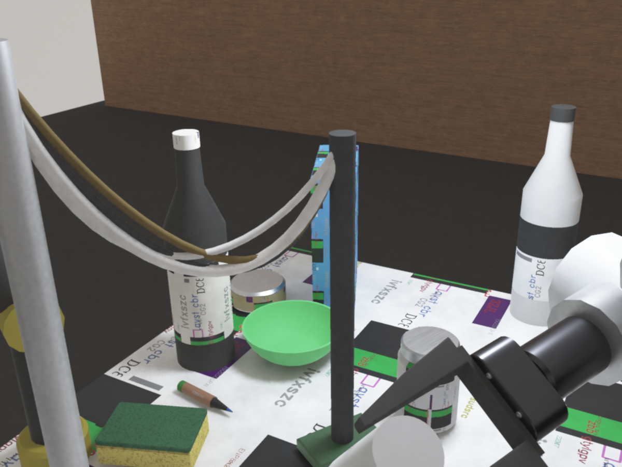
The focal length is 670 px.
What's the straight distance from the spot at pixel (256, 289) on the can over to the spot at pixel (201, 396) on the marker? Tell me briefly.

227 mm or so.

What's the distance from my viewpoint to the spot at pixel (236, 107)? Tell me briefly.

Its depth is about 5418 mm.

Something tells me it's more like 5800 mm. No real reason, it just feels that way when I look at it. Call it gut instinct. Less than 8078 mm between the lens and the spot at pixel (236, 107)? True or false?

true

